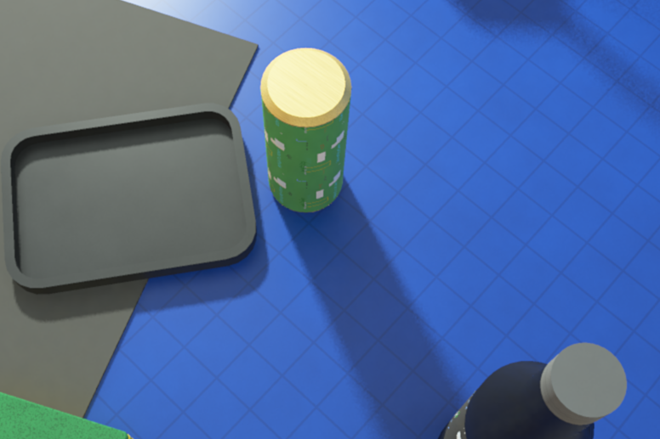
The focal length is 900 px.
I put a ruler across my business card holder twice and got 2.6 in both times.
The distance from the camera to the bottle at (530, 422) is 15.7 in.
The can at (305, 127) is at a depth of 20.2 in.
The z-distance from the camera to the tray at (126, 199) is 24.7 in.
